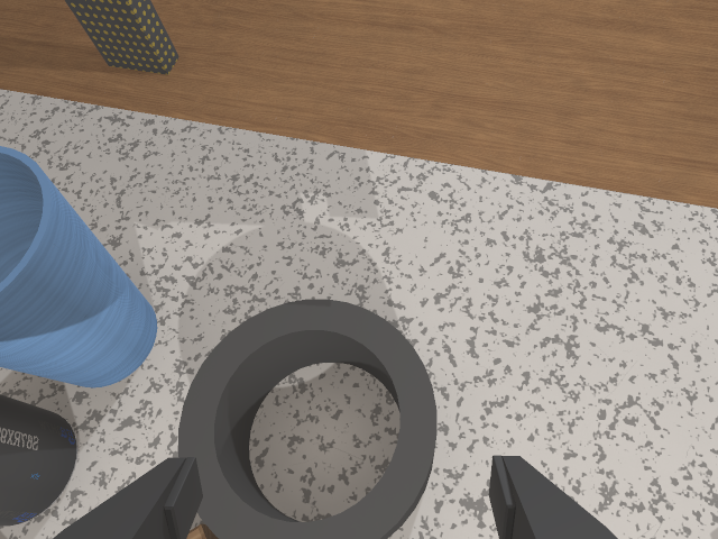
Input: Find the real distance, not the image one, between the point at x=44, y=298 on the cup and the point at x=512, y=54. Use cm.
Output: The direct distance between the point at x=44, y=298 on the cup and the point at x=512, y=54 works out to 145.6 centimeters.
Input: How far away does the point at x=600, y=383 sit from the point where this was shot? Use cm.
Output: The z-distance from the camera to the point at x=600, y=383 is 25.1 centimeters.
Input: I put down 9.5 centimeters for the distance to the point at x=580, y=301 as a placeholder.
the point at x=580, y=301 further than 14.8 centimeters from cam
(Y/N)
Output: Y
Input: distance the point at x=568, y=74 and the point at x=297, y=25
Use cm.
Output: The distance from the point at x=568, y=74 to the point at x=297, y=25 is 78.9 centimeters.
